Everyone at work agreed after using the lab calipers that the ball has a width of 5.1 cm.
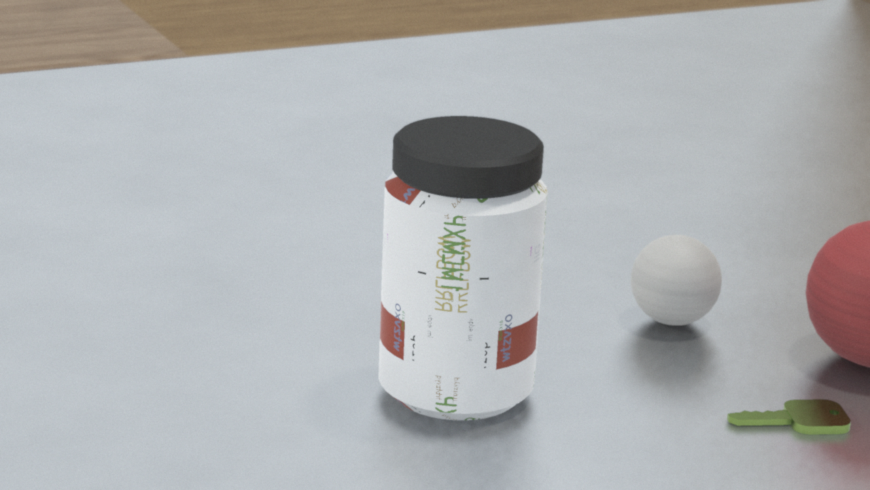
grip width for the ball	5.1 cm
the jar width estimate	8.1 cm
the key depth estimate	93.9 cm
